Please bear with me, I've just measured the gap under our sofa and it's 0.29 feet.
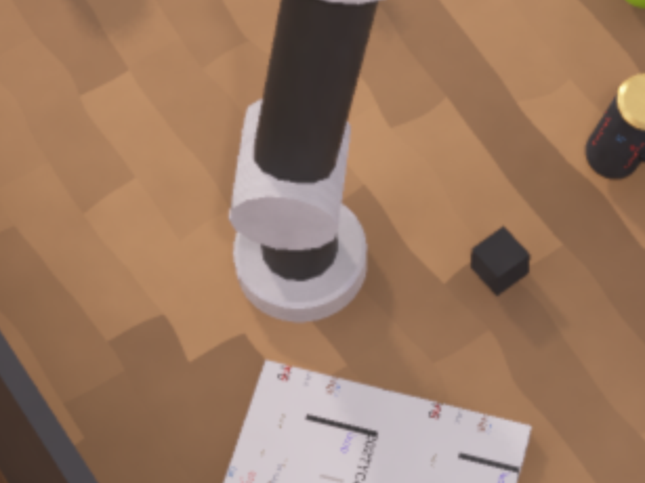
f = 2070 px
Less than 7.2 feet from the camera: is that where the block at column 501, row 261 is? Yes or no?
Yes
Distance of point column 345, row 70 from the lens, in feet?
5.1
